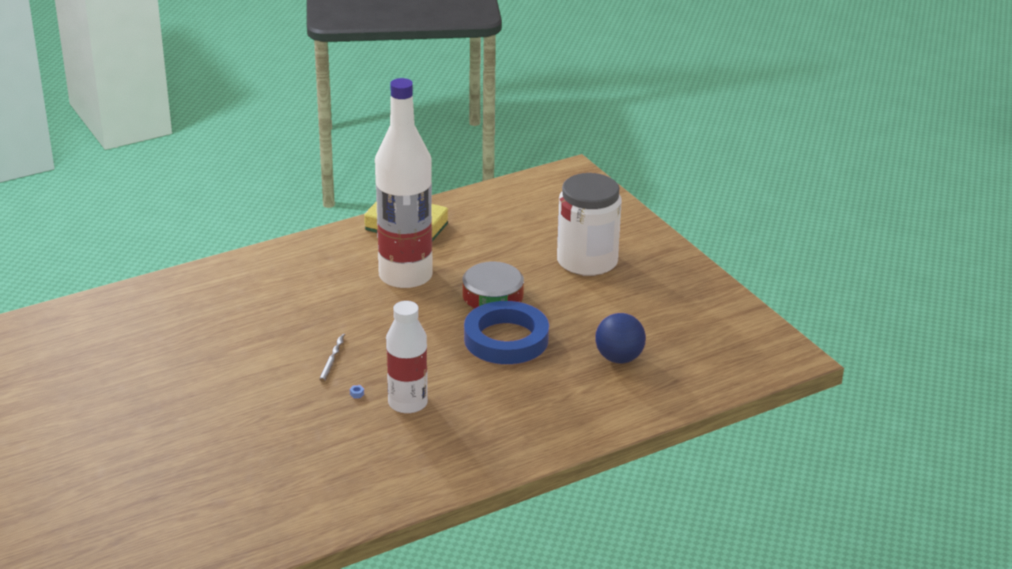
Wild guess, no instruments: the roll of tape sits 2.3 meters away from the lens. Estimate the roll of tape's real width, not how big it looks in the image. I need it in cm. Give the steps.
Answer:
Distance ~ 227.6 cm
Endpoints: (464, 332), (548, 332)
Span in the image = 548 - 464 = 84 px
Focal length ~ 1710 px
Real span = distance * span in the image / focal length = 227.6 * 84 / 1710 = 11.2 cm
